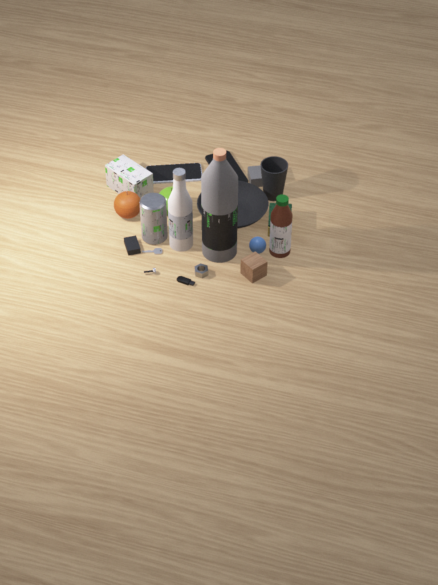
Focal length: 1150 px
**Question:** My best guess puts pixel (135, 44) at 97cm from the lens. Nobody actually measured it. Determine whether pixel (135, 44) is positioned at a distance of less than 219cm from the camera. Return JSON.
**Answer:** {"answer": false}

